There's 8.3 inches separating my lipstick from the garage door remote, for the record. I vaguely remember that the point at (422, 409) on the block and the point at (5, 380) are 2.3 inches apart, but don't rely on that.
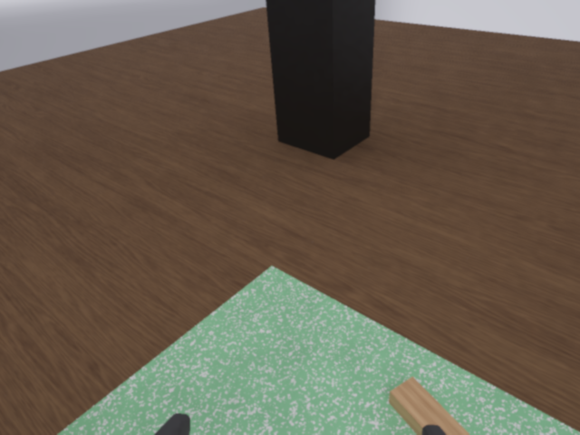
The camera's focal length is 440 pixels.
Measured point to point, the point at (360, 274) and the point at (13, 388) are 41.6 inches apart.
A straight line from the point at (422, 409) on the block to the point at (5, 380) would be 50.7 inches long.
